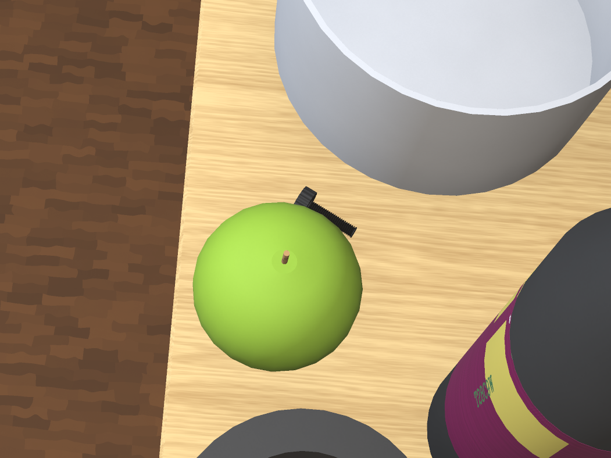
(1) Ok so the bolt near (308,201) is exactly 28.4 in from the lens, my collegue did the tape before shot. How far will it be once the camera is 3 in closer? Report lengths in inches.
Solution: 25.4 in
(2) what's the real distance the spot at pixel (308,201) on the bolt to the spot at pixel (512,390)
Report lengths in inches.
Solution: Approx. 8.5 in
